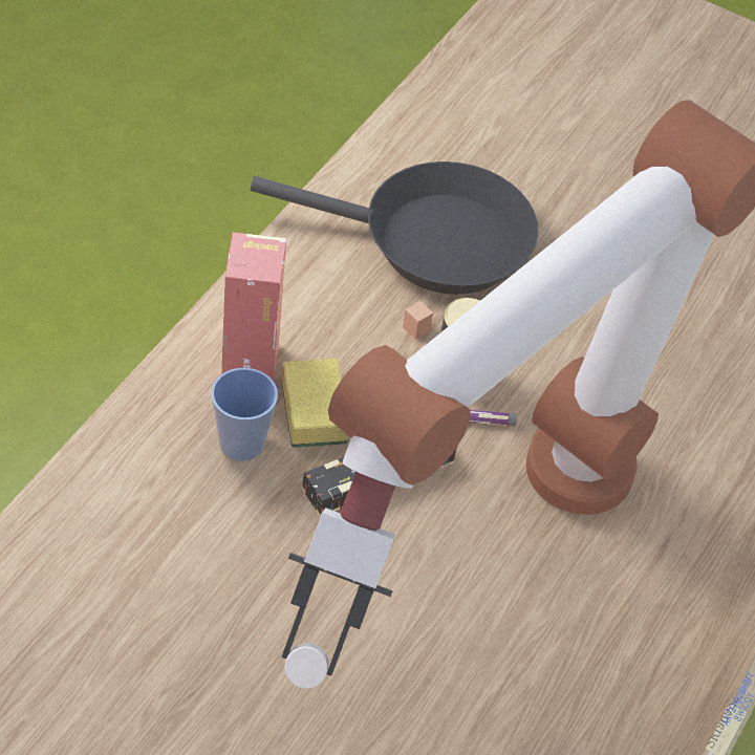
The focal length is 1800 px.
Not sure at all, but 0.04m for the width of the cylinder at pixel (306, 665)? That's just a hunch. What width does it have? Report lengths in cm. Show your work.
Depth ≈ 196.9 cm
Edges: (289, 656), (325, 675)
Apparent span = √((325 − 289)² + (675 − 656)²) = 41 px
Real span = depth × apparent span ÷ focal length = 196.9 × 41 ÷ 1800 = 4.5 cm
